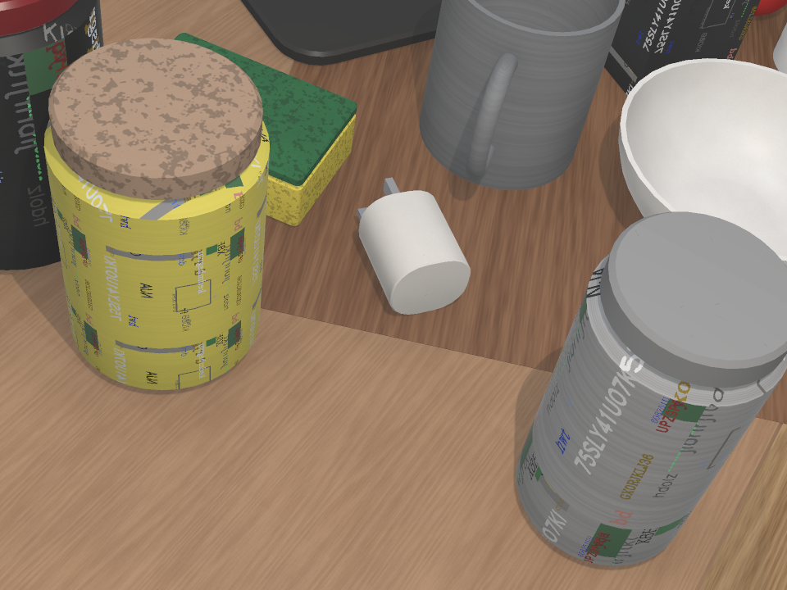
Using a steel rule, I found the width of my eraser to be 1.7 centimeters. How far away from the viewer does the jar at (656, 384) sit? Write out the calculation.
Actual span ≈ 7.3 cm
Edges: (569, 333), (736, 444)
Apparent span = √((736 − 569)² + (444 − 333)²) = 201 px
Focal length ≈ 1130 px
Distance = focal length × actual span ÷ apparent span = 1130 × 7.3 ÷ 201 = 41.0 cm
